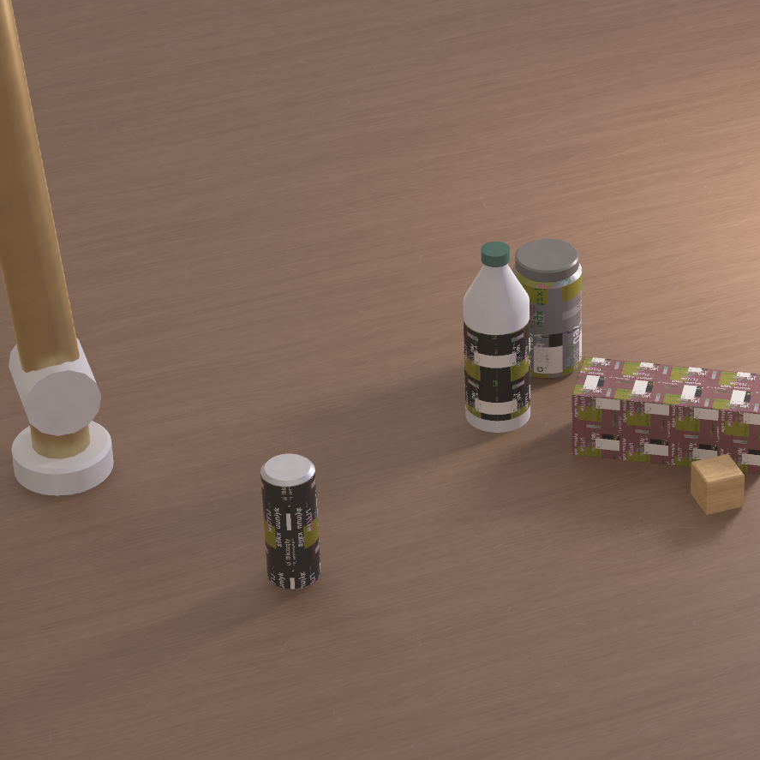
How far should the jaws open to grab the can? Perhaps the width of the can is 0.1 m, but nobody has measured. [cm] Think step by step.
Depth ≈ 314.0 cm
Edges: (264, 523), (317, 520)
Span in pixels = √((317 − 264)² + (523 − 520)²) = 53 px
Focal length ≈ 3210 px
Actual span = depth × span in pixels ÷ focal length = 314.0 × 53 ÷ 3210 = 5.2 cm
